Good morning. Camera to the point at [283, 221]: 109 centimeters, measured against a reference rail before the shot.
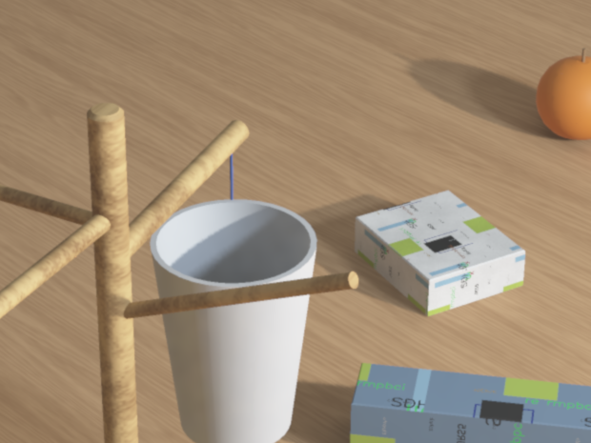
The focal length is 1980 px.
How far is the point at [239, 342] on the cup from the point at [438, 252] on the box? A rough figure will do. 35 centimeters
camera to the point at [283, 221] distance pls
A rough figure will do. The depth is 109 centimeters.
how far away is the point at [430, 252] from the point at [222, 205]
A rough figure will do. Straight line: 31 centimeters.
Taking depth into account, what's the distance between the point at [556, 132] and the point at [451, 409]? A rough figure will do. I get 43 centimeters.
